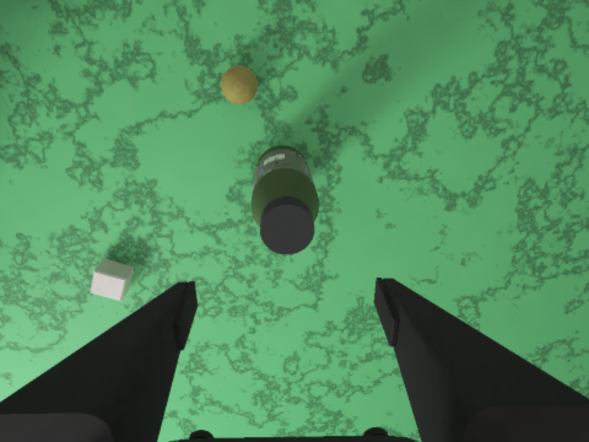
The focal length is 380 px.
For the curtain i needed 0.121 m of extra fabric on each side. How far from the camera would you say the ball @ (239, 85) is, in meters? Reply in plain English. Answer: The ball @ (239, 85) has a depth from the camera of 0.261 m.
